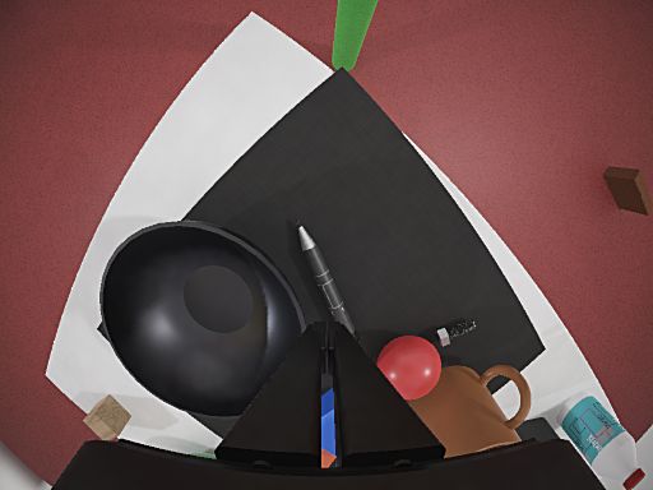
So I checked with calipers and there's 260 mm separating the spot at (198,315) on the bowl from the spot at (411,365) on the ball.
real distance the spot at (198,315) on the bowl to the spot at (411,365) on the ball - 260 mm
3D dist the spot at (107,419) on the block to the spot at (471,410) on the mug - 543 mm
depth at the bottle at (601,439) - 324 mm
